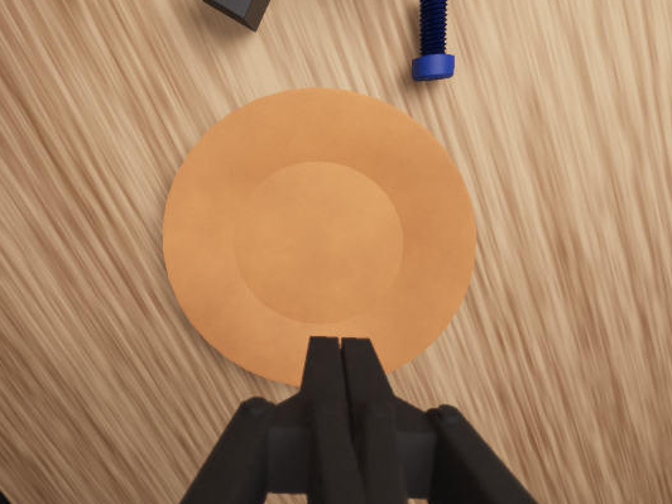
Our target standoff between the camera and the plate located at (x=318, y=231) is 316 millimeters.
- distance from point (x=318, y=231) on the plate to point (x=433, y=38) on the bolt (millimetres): 138
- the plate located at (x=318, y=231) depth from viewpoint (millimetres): 288
